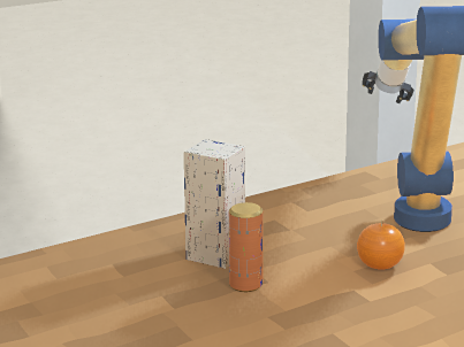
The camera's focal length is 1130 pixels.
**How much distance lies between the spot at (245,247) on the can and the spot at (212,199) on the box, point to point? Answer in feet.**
0.4 feet

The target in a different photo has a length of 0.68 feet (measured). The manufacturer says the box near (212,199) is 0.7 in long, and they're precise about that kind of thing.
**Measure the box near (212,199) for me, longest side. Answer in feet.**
Roughly 0.7 feet. The 0.7 in figure must have the wrong number or unit.

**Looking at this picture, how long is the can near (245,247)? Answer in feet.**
0.5 feet

